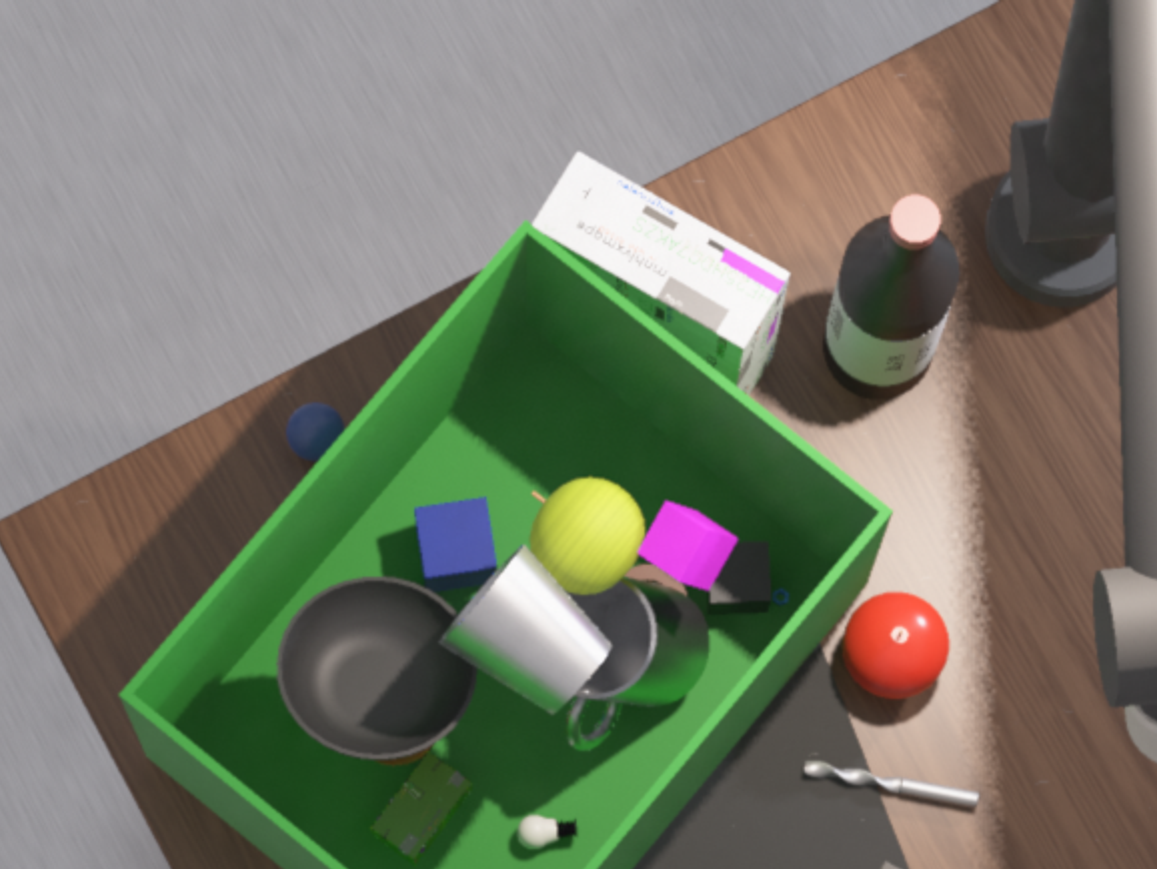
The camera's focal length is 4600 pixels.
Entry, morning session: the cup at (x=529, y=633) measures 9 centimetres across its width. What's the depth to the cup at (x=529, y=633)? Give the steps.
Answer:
Real size: about 9.0 cm (as stated)
Edges: (478, 591), (583, 681)
Size in the image = sqrt((583 - 478)^2 + (681 - 591)^2) = 138 px
Distance from the camera = focal length * real size / size in the image = 4600 * 9.0 / 138 = 300.0 cm
